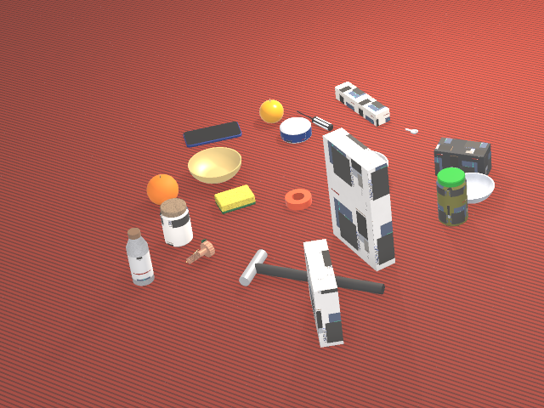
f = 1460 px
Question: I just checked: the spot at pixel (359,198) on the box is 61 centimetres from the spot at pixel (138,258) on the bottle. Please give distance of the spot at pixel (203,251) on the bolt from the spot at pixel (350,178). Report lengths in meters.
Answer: 0.48

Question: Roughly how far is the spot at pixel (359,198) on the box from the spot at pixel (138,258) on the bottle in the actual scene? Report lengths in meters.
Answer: 0.61

